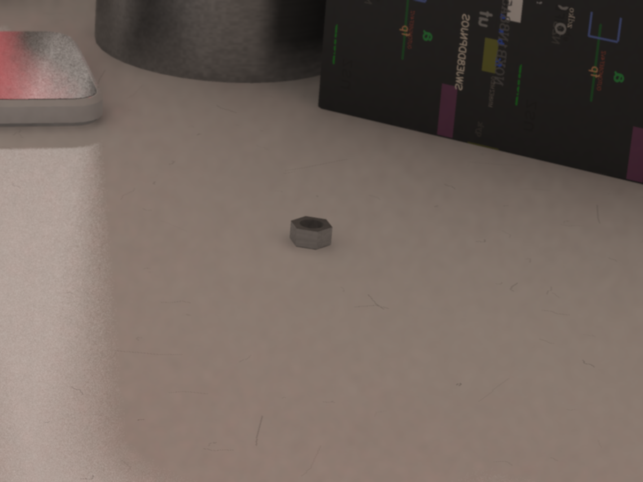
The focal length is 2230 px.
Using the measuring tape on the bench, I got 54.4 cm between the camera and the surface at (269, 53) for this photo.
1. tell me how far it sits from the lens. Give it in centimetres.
54.4 cm
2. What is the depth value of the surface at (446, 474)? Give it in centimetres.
36.2 cm
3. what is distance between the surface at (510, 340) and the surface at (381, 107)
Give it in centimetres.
12.1 cm
